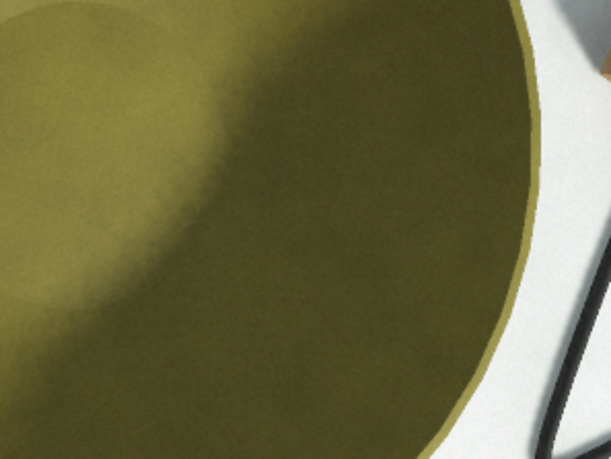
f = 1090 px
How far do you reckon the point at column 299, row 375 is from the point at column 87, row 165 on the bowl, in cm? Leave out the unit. 7.5
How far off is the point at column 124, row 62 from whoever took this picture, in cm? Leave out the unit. 26.6
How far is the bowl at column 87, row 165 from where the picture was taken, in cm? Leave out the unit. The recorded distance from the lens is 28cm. 28
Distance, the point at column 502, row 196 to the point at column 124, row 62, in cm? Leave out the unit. 10.3
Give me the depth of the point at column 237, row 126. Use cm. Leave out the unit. 29.8
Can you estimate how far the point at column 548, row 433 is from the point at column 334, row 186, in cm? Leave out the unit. 13.3
